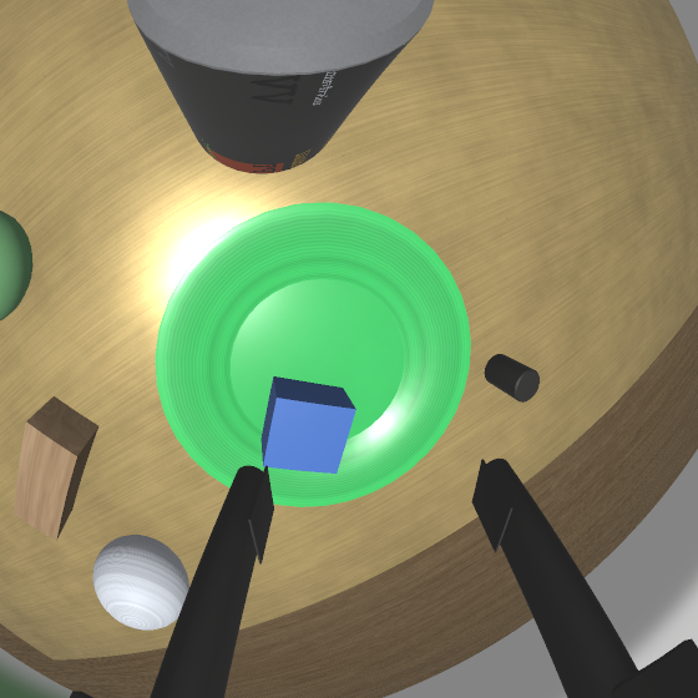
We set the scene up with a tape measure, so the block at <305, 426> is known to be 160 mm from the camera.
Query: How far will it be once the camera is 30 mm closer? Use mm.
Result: 130
